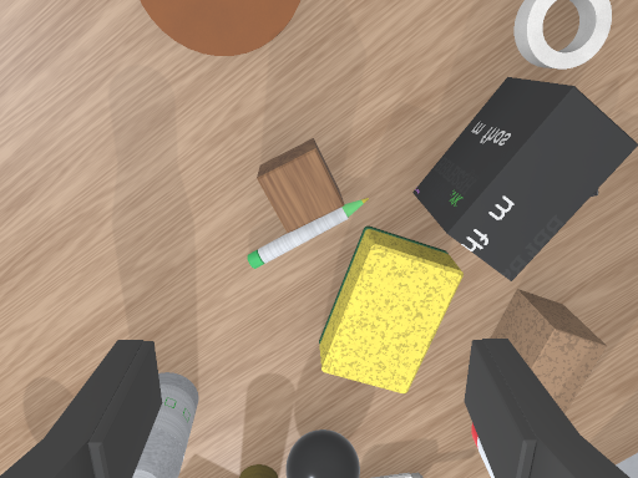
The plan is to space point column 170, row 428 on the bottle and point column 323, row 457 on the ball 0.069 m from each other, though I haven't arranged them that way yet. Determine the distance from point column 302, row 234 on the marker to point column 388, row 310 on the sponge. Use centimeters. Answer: 7.6cm
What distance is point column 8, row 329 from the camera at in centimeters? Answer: 37.9cm
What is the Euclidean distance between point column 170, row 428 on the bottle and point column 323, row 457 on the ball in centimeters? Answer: 11.2cm
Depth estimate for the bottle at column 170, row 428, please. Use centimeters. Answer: 34.7cm
